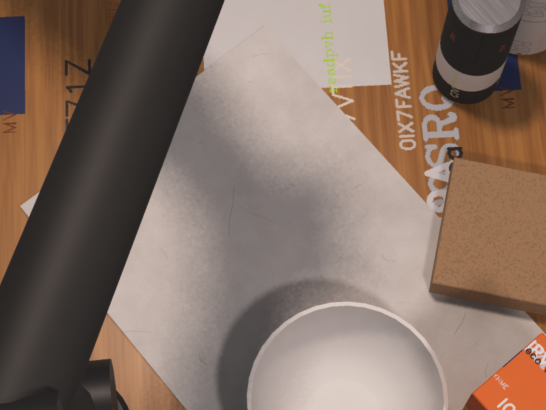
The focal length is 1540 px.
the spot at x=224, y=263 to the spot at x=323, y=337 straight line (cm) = 10.1
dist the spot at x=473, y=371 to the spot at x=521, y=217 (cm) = 12.2
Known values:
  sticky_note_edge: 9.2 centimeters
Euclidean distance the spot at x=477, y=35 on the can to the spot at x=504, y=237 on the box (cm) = 15.7
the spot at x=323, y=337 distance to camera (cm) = 113
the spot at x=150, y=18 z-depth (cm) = 77
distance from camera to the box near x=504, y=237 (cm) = 115.9
